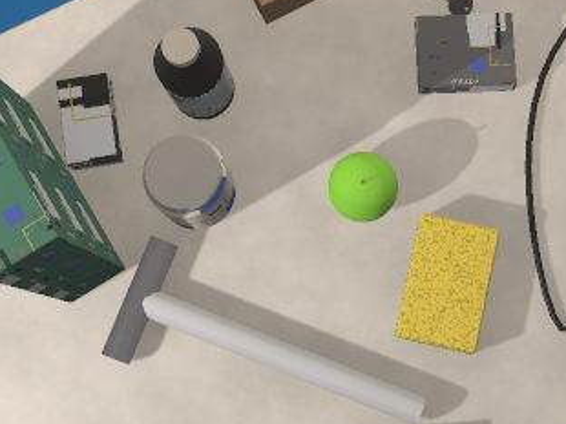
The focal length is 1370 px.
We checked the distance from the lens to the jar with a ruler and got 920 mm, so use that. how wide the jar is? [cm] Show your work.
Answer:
Depth = 92.0 cm (your figure)
Edges: (161, 209), (217, 152)
Size in pixels = sqrt((217 - 161)^2 + (209 - 152)^2) = 80 px
True size = depth * size in pixels / focal length = 92.0 * 80 / 1370 = 5.4 cm
